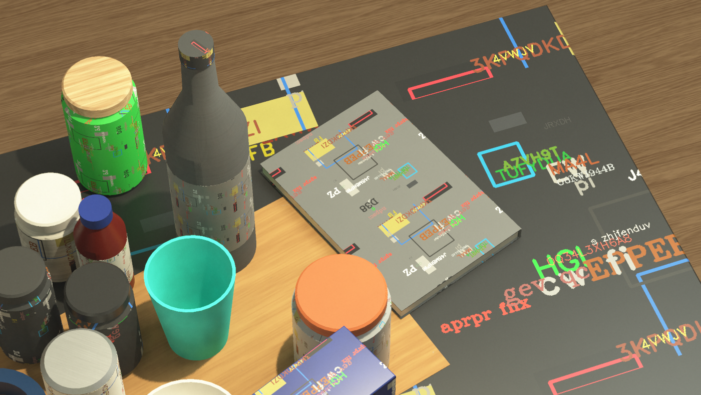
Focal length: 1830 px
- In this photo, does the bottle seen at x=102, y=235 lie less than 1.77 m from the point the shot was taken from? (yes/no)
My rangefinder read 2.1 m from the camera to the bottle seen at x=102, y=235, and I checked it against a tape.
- No.
